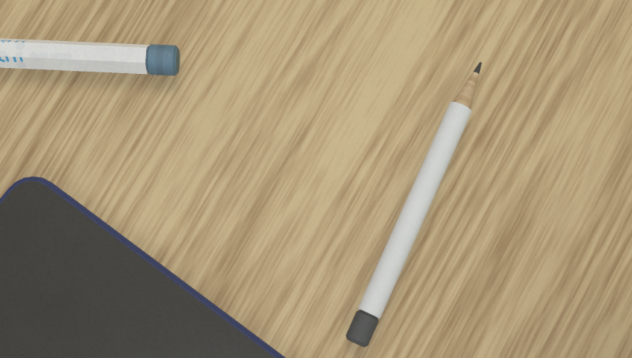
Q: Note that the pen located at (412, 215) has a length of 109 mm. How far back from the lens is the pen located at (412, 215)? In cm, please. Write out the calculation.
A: Actual size ≈ 10.9 cm (given)
Endpoints: (355, 343), (481, 63)
Size in the image = √((481 − 355)² + (343 − 63)²) = 307 px
Focal length ≈ 950 px
Depth = focal length × actual size ÷ size in the image = 950 × 10.9 ÷ 307 = 33.7 cm
